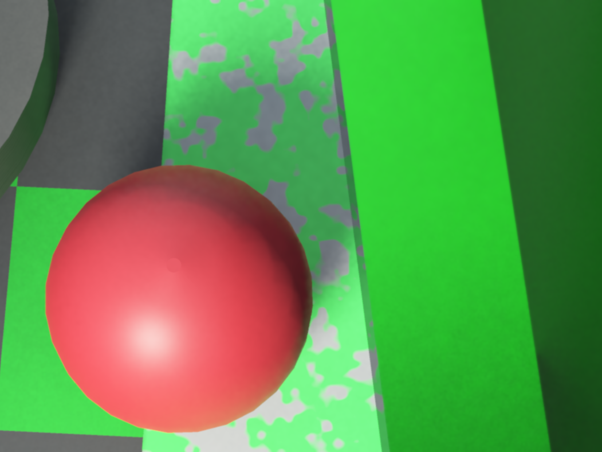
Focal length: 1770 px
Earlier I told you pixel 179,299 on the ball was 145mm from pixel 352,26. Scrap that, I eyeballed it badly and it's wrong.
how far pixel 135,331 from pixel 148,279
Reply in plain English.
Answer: Estimated: 11mm.
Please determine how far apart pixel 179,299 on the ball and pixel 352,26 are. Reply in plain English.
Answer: It's about 885mm.
